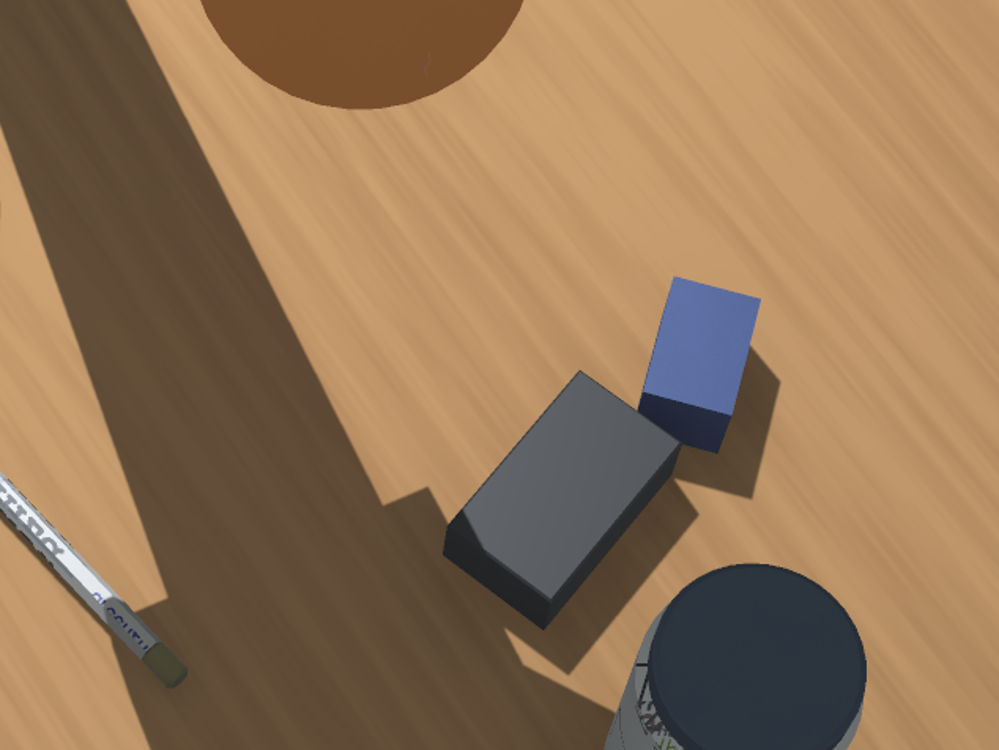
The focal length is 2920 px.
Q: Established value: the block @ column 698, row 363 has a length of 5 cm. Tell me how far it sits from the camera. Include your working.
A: Actual size = 5.0 cm (from the question)
Edges: (677, 438), (717, 287)
Apparent size = sqrt((717 - 677)**2 + (438 - 287)**2) = 156 px
Distance = focal length * actual size / apparent size = 2920 * 5.0 / 156 = 93.6 cm
